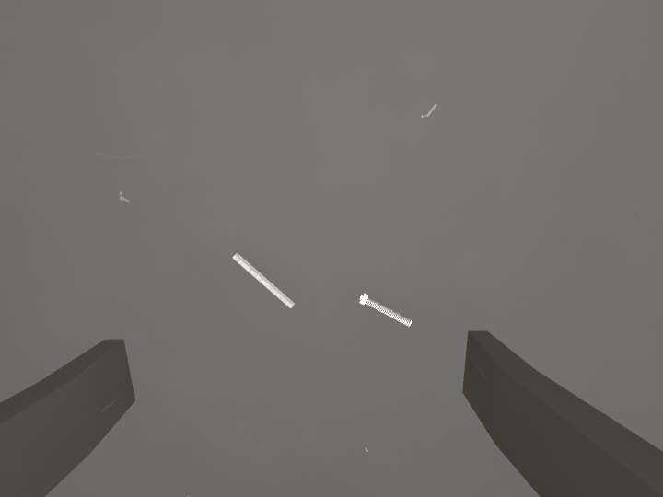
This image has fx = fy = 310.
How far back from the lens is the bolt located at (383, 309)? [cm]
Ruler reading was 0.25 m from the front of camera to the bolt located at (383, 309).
25cm
